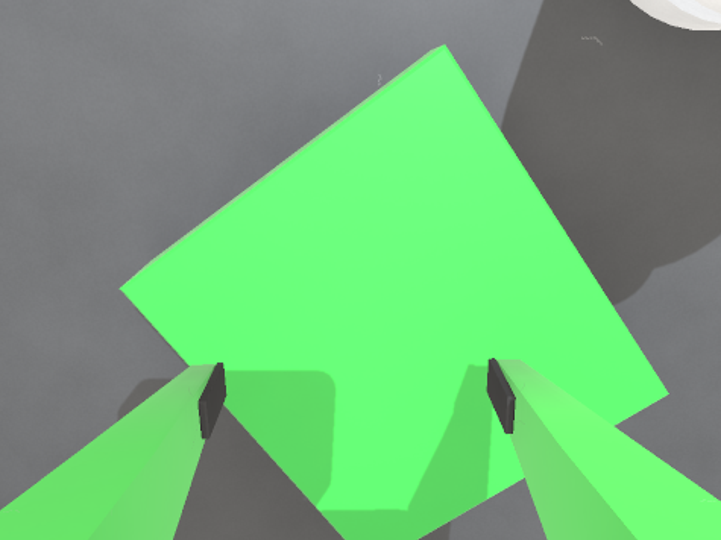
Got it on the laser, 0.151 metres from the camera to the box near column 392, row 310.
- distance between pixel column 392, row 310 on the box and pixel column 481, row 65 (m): 0.07
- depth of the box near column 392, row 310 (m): 0.151
